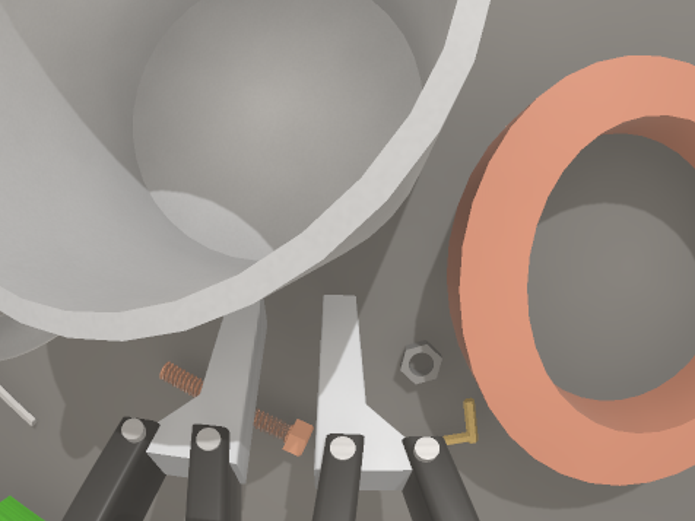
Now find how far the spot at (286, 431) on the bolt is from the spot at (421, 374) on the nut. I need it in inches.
1.5
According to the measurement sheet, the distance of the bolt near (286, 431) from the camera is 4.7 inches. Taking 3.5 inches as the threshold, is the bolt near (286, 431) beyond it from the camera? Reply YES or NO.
YES
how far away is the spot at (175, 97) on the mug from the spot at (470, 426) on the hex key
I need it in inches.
4.7
